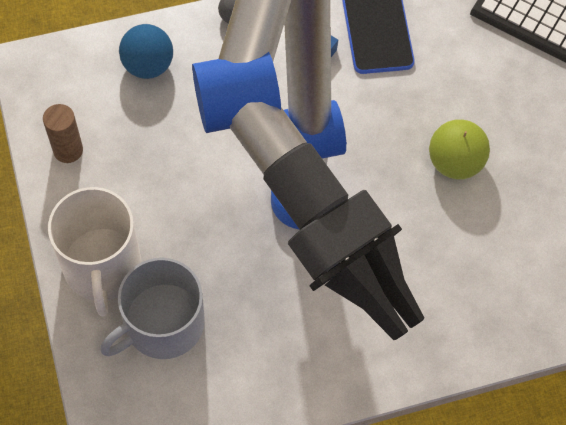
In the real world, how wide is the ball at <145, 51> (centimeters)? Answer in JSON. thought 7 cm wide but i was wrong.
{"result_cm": 6}
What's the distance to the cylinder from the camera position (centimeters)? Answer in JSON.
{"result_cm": 132}
